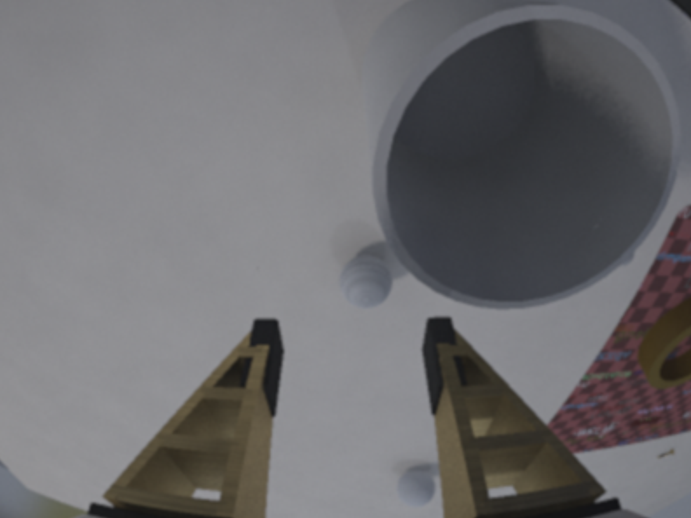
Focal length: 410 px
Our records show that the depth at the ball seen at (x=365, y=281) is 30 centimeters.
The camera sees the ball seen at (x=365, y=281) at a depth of 30 centimeters.
